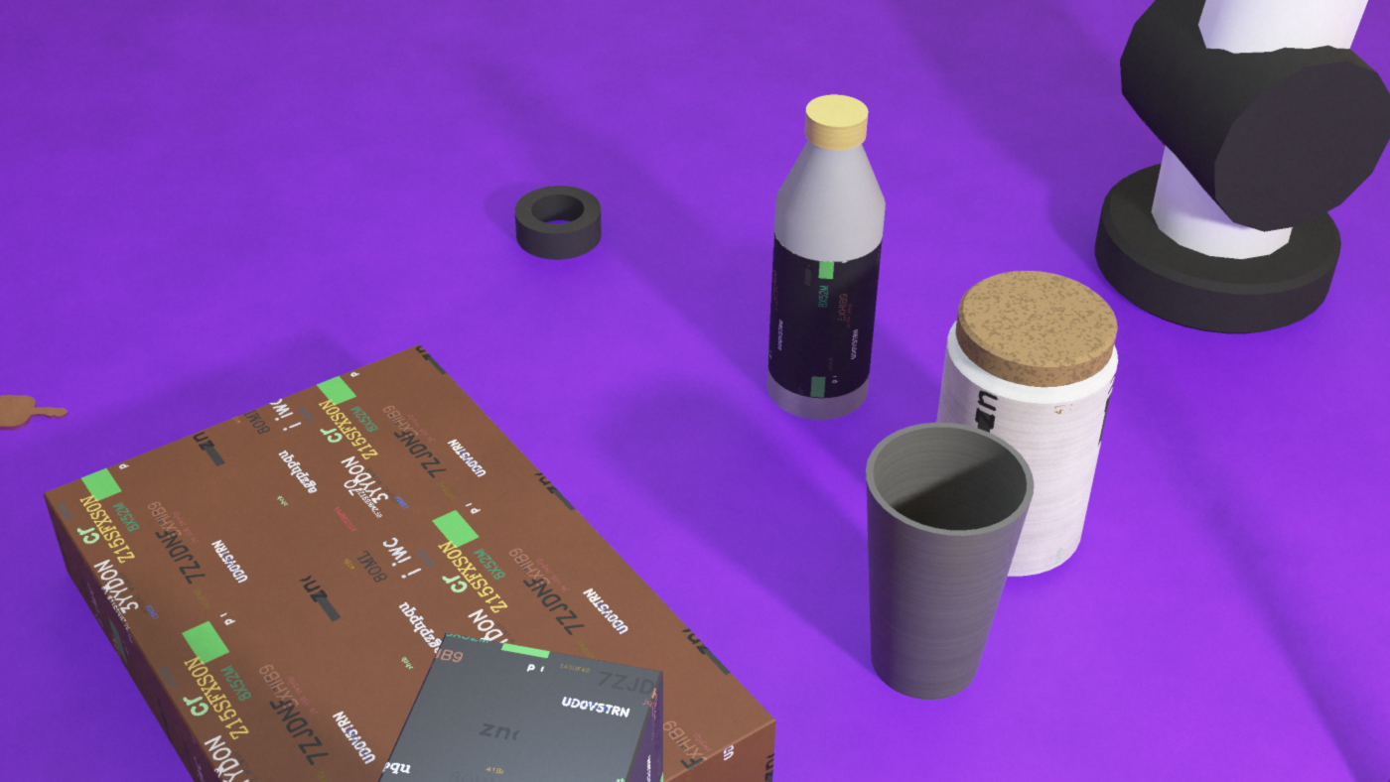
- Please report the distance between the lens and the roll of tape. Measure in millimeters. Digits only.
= 1037
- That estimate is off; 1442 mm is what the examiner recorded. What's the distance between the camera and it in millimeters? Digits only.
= 1442
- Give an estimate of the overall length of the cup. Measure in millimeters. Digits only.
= 173
